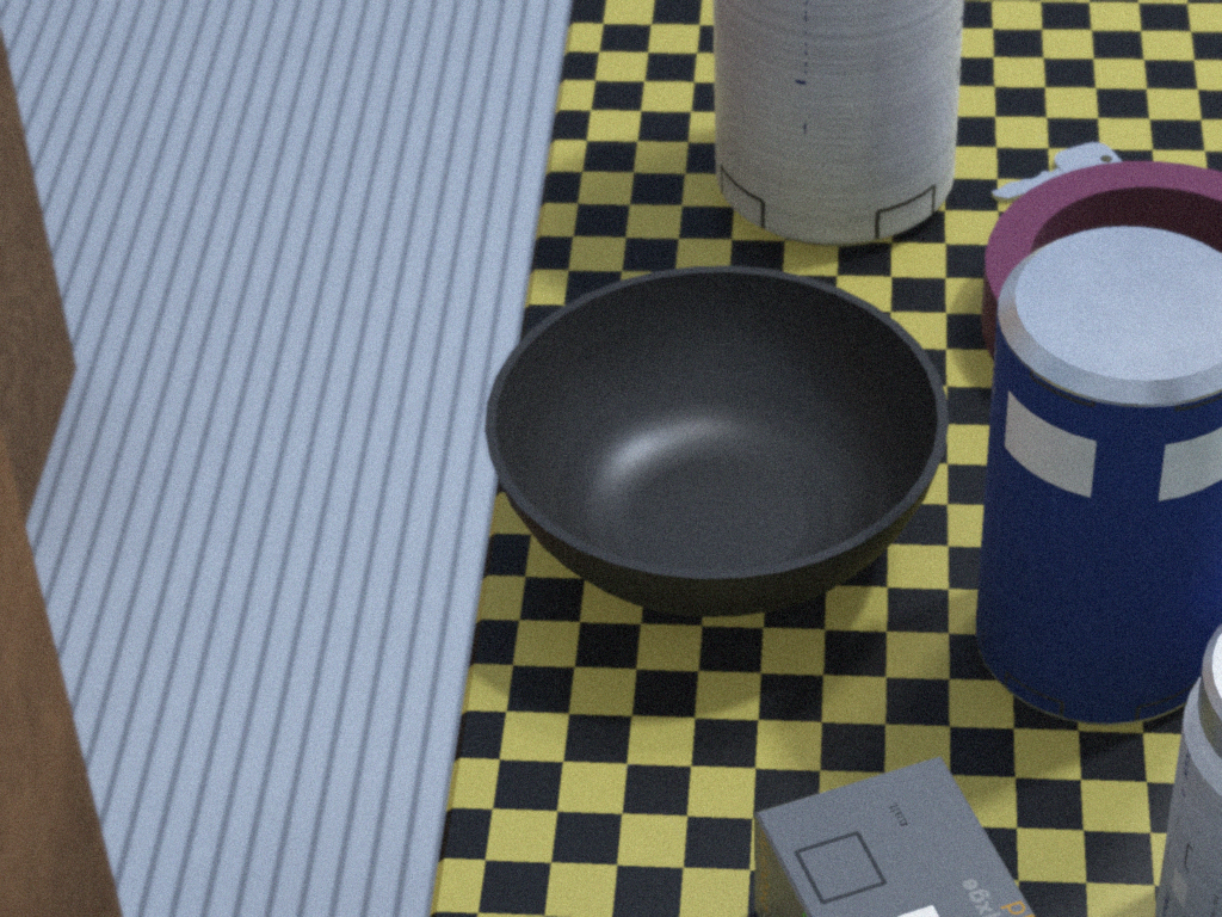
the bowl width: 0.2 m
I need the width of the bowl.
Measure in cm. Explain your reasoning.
Physical span: about 20.0 cm (from the question)
No estimate is needed, so the answer is 20.0 cm.
